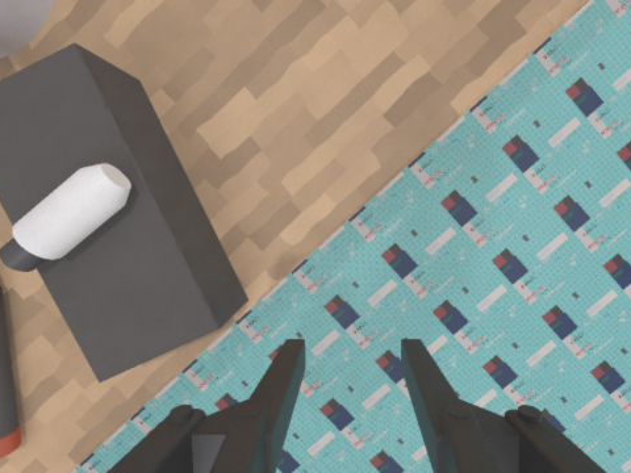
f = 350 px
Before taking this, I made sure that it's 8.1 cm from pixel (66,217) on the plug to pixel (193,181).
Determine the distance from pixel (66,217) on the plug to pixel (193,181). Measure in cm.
8.1 cm.
